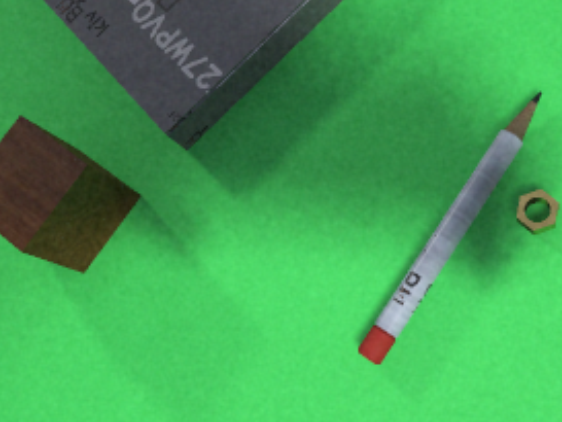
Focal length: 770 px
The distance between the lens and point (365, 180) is 282 millimetres.
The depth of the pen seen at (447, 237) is 256 millimetres.
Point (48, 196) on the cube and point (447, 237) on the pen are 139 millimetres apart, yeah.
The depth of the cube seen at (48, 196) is 281 millimetres.
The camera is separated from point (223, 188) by 301 millimetres.
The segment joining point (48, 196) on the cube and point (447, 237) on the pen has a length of 139 millimetres.
